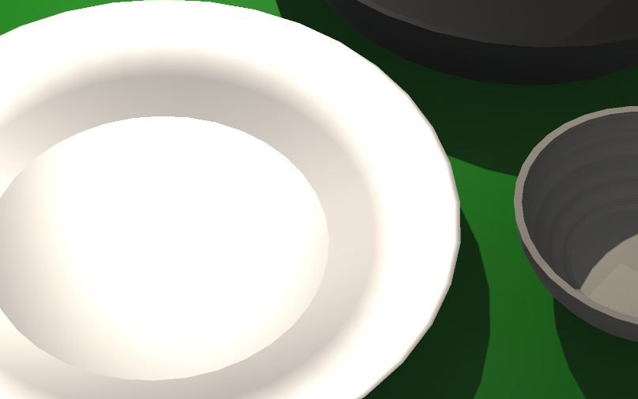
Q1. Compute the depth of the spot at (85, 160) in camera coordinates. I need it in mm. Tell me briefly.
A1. 698 millimetres.

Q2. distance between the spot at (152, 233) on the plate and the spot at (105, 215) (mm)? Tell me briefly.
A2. I'd say 21 millimetres.

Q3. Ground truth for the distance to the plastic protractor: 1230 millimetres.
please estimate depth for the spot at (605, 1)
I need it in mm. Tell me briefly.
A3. It's 769 millimetres away.

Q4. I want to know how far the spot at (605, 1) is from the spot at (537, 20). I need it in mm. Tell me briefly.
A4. Somewhere around 34 millimetres.

